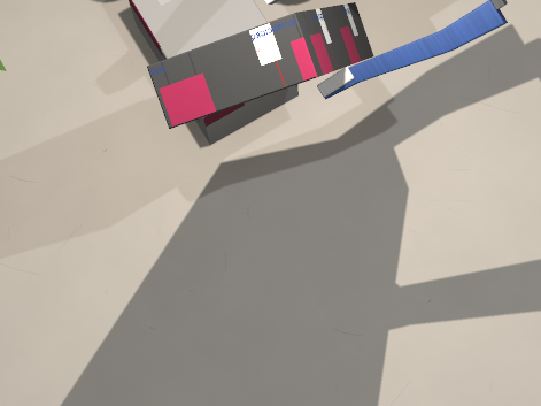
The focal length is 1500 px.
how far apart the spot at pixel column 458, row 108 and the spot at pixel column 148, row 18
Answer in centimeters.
Approximately 25.9 cm.
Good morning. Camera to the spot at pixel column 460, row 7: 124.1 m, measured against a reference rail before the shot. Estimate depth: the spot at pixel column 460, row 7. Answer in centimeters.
124.1 m can't be right. It looks like about 124.1 cm.
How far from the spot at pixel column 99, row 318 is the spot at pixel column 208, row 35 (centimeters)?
It's about 23.5 cm.
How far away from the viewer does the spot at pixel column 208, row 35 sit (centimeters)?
Close to 117.5 cm.
